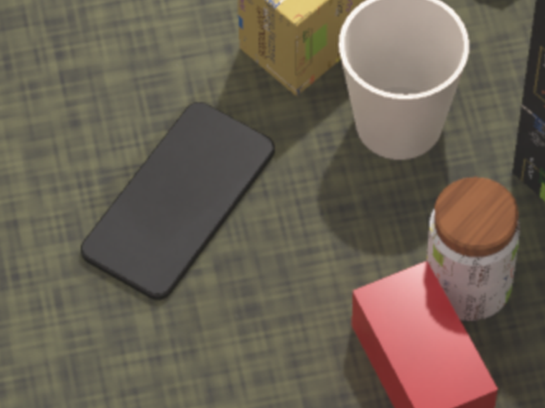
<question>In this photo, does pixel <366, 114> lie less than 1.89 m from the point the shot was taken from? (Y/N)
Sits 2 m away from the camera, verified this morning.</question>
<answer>N</answer>
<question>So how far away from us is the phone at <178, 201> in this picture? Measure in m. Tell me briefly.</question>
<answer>In camera coordinates, the phone at <178, 201> has a depth of 2.03 m.</answer>
